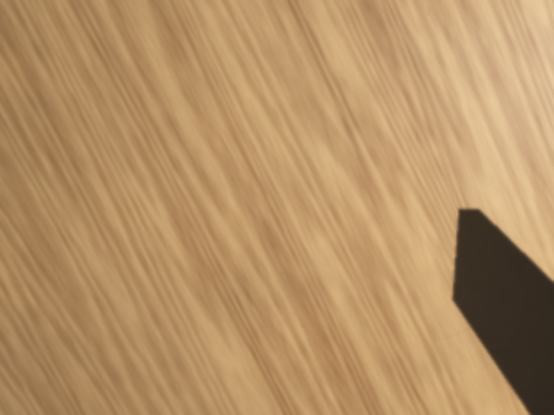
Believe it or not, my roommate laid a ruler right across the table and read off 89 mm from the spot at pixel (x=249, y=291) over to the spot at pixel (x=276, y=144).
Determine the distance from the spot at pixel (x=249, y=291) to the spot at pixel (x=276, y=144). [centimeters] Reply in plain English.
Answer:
The stated value is 8.9cm.
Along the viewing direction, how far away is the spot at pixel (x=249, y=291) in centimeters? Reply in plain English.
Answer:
Depth: 43.5cm.
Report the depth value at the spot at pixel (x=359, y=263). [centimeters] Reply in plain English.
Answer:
The camera is 43.3cm from the spot at pixel (x=359, y=263).
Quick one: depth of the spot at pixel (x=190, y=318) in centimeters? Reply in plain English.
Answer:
The camera is 43.8cm from the spot at pixel (x=190, y=318).
